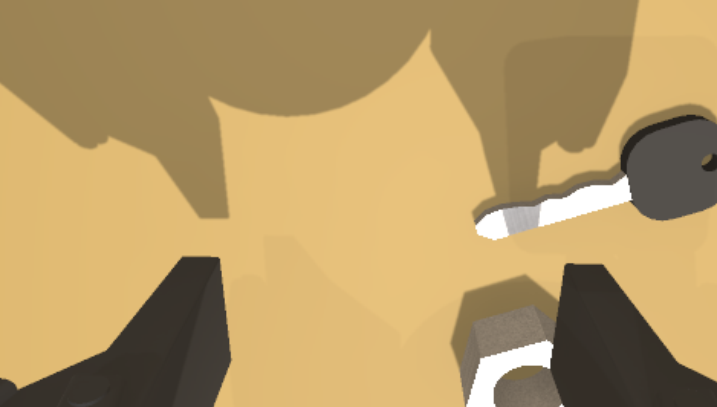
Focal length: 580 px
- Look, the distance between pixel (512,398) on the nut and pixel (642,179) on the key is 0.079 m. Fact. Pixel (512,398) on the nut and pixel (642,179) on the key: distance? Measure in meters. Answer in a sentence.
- The vector from pixel (512,398) on the nut to pixel (642,179) on the key has a length of 0.079 m.
